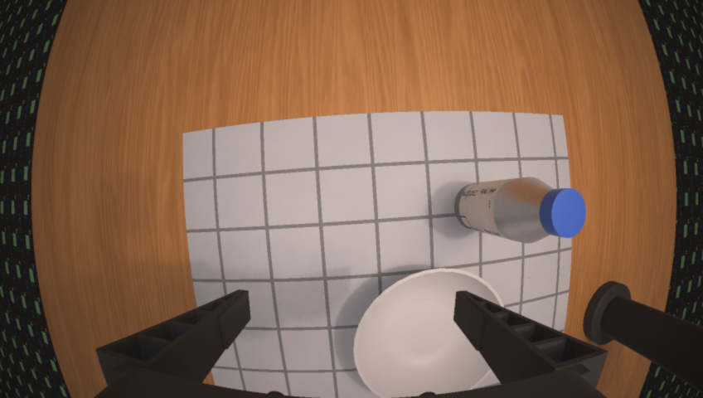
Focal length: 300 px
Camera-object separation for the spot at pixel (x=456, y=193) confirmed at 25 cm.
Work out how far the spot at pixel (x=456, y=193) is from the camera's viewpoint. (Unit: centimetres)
25

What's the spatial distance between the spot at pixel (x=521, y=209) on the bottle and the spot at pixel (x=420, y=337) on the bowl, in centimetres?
15.5

